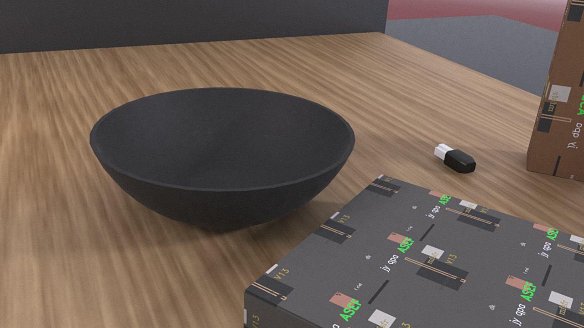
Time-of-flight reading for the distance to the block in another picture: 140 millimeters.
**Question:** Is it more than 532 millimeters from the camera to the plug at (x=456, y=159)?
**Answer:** No

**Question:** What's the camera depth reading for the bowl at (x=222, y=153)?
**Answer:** That's 435 millimeters.

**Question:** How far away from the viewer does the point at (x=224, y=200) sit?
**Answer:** 296 millimeters from the camera.

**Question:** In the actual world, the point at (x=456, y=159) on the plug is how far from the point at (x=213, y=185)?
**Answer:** approx 199 millimeters

